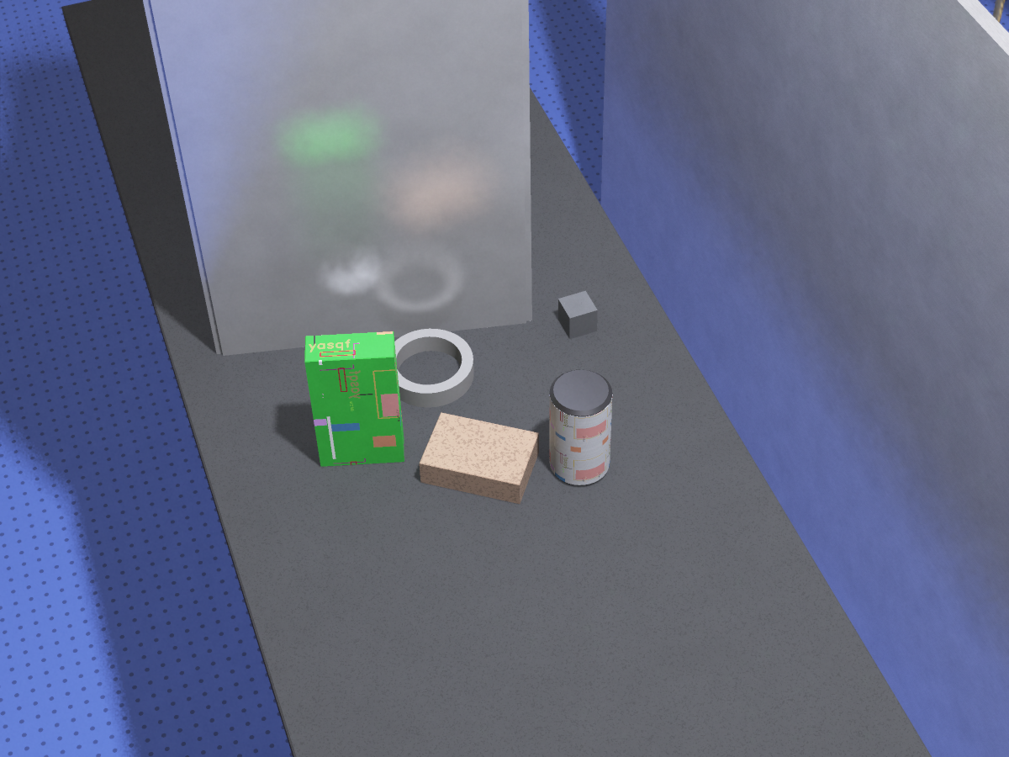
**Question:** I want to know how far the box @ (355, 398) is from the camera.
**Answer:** 1.8 m

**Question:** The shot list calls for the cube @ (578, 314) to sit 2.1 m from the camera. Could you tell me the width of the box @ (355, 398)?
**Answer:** 0.1 m

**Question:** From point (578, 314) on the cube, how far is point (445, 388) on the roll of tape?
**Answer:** 0.2 m

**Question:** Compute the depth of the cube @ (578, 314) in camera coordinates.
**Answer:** 2 m

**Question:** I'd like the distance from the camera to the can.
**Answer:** 1.8 m

